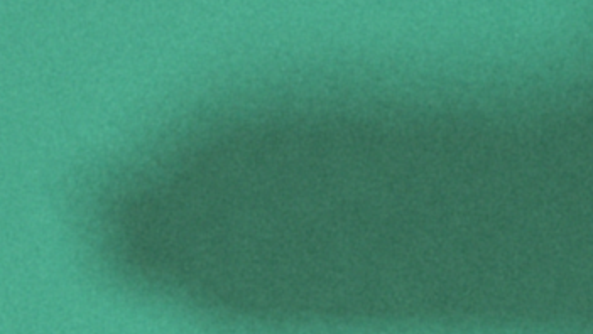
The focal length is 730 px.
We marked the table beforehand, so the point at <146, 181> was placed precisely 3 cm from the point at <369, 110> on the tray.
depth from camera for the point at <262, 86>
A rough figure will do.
9 cm.
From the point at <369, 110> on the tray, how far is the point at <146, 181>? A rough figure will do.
3 cm.
